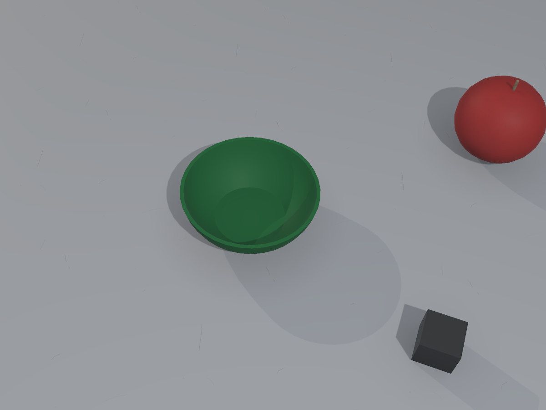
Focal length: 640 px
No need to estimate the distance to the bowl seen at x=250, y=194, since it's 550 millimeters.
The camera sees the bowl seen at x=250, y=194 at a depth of 550 millimeters.
